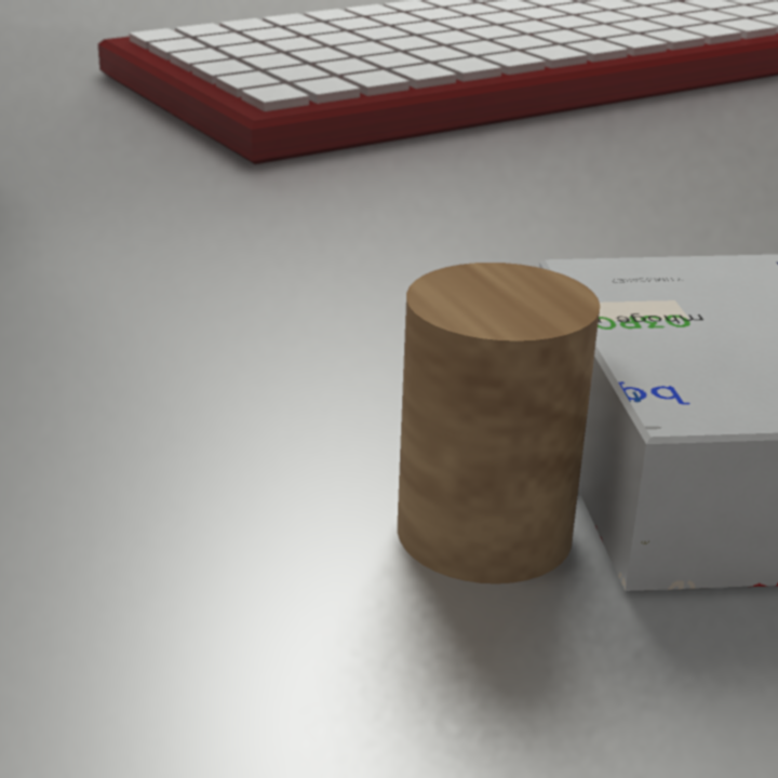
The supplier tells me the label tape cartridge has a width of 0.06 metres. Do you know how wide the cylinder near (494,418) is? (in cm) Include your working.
Depth ≈ 20.2 cm
Edges: (401, 417), (585, 428)
Apparent span = √((585 − 401)² + (428 − 417)²) = 184 px
Focal length ≈ 1280 px
True span = depth × apparent span ÷ focal length = 20.2 × 184 ÷ 1280 = 2.9 cm
